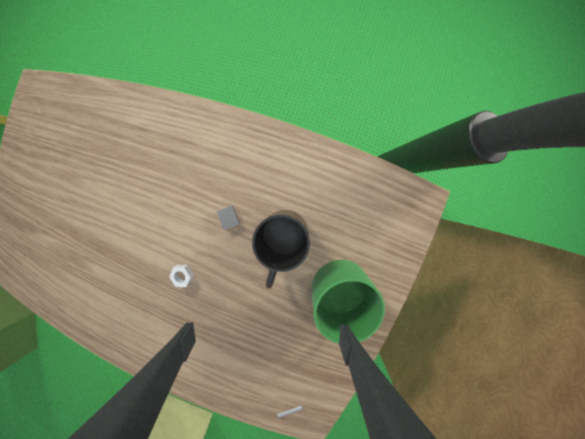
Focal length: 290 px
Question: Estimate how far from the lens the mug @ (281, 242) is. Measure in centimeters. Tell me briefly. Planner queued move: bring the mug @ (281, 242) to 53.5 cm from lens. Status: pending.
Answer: 43.5 cm from the camera.

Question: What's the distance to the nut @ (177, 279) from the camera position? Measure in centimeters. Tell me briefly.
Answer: Approximately 44.3 cm.

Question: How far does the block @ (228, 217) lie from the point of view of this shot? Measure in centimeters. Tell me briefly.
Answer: I'd say 42.5 cm.

